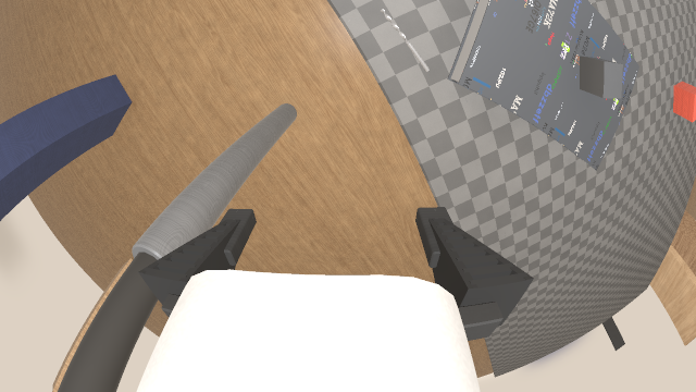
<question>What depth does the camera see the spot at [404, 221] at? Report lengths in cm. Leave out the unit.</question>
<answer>127.2</answer>
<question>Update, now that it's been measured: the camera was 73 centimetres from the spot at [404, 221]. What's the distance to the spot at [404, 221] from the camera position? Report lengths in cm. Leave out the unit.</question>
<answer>73</answer>
